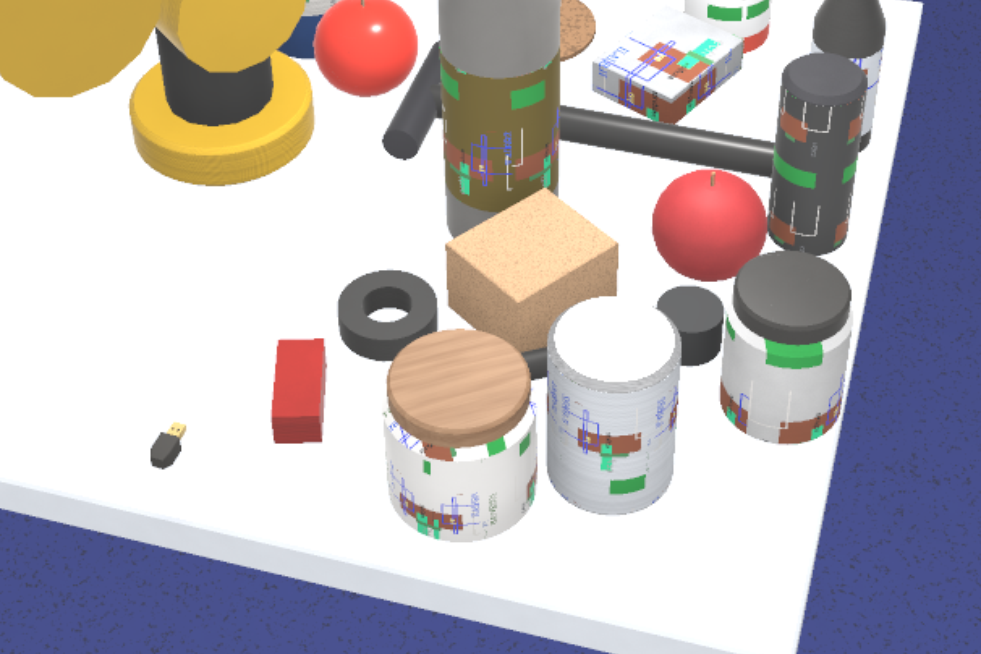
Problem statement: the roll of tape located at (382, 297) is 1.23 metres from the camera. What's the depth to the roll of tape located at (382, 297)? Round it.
1.23 metres.
